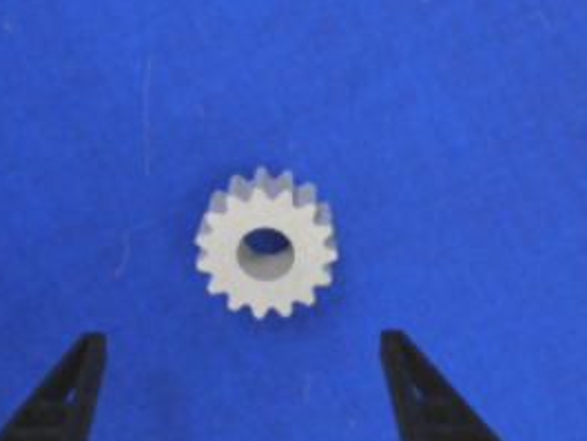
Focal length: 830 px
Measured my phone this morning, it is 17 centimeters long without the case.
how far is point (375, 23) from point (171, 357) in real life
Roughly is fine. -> Around 9 centimeters.
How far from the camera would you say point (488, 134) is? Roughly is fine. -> Around 17 centimeters.
